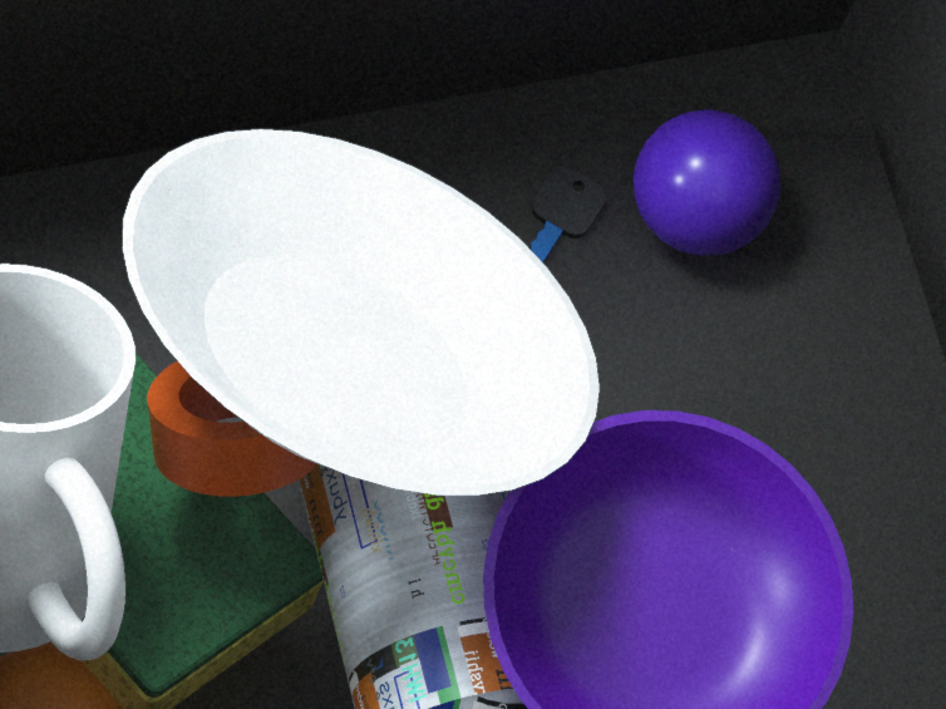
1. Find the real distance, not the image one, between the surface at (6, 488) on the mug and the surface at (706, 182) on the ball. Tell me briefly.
298mm or so.
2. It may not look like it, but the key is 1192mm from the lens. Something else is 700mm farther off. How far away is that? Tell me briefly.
That would be 1892mm.
